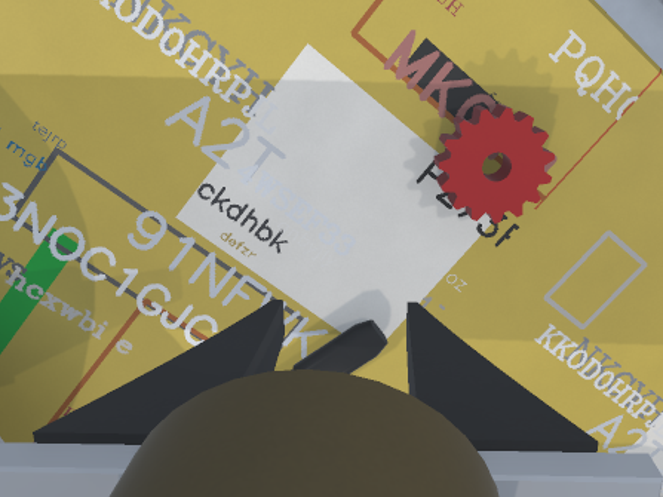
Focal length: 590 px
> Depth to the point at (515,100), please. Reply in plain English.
The point at (515,100) sits about 19.8 cm away.
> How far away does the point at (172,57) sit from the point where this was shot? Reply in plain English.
Depth: 19.5 cm.
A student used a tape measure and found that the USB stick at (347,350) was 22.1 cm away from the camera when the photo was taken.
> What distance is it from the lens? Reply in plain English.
Depth: 22.1 cm.
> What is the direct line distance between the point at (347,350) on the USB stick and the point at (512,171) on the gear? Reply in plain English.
It comes to 8.8 cm.
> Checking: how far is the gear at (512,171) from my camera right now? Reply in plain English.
19.5 cm from the camera.
